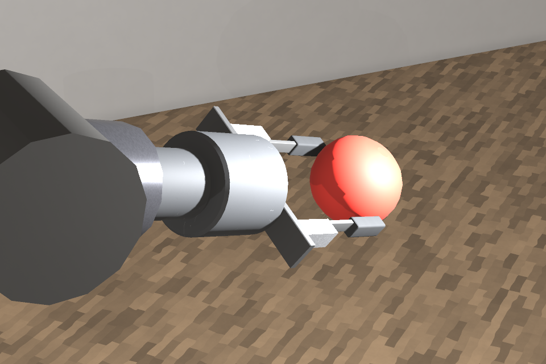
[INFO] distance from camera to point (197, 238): 265.3 centimetres.
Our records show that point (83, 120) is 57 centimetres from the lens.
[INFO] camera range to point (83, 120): 57 centimetres.
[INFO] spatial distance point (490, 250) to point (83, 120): 214.1 centimetres.
